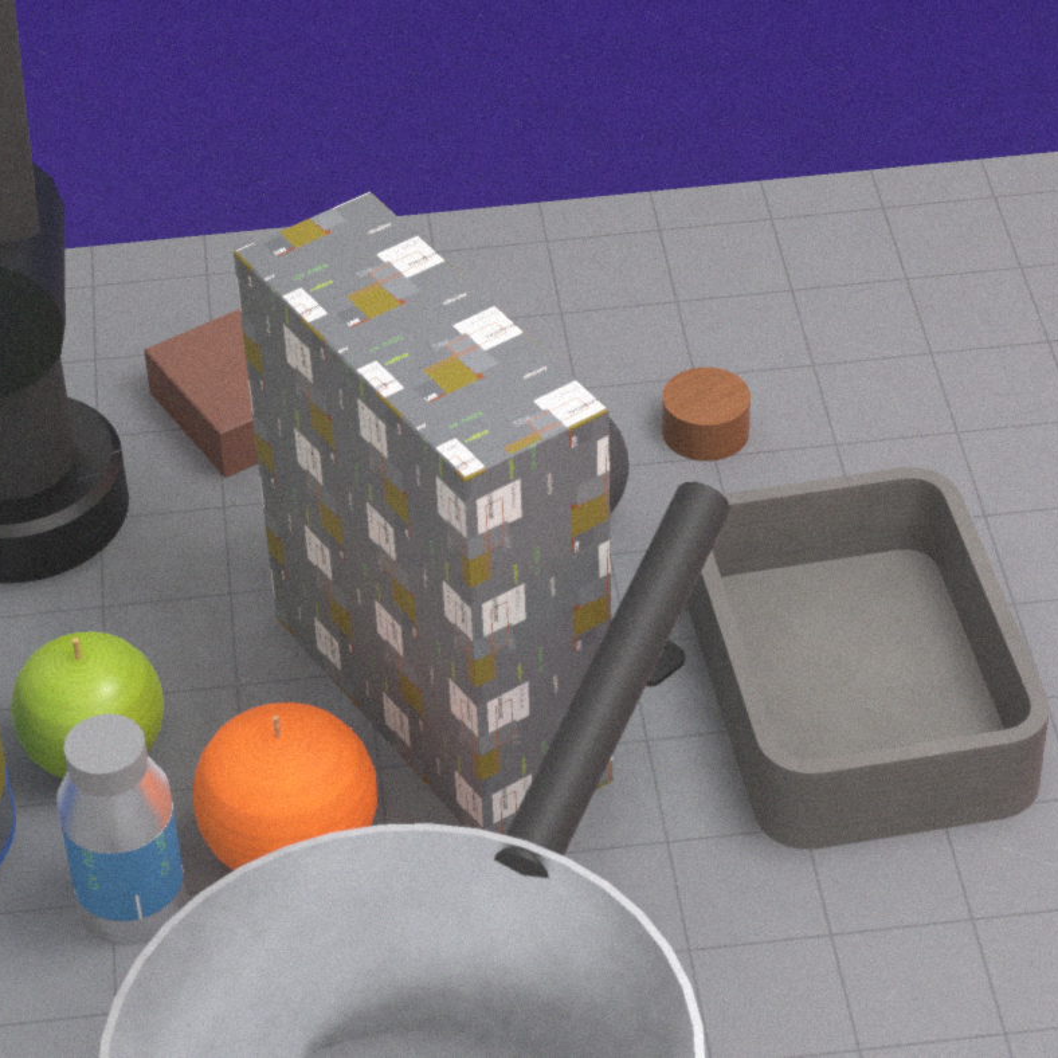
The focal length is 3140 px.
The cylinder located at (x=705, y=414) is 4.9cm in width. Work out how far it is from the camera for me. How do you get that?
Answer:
Actual size ≈ 4.9 cm (as stated)
Edges: (662, 414), (749, 414)
Size in pixels = 749 − 662 = 87 px
Distance from the camera = focal length × actual size / size in pixels = 3140 × 4.9 / 87 = 176.9 cm
